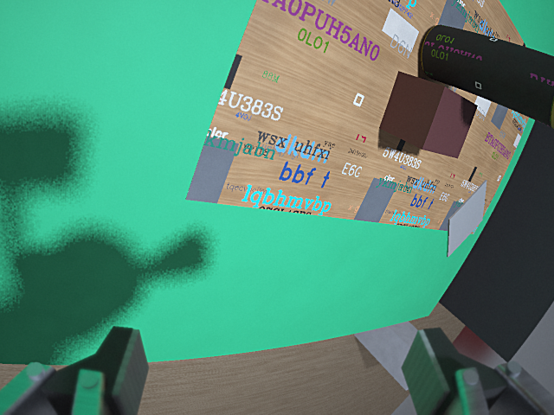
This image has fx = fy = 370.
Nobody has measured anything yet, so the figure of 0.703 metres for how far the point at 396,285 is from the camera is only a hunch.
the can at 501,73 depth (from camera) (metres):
0.227
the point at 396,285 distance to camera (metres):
0.486
